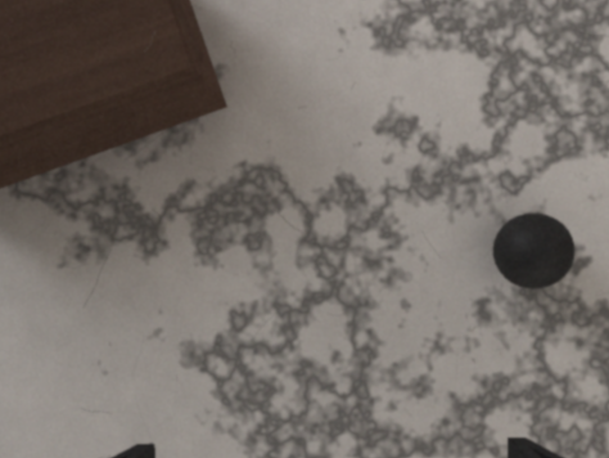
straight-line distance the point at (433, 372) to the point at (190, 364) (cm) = 9
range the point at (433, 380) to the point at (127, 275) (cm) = 13
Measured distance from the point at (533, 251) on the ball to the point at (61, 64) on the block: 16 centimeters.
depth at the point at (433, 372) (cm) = 18
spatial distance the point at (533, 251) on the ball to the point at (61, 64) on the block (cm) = 16
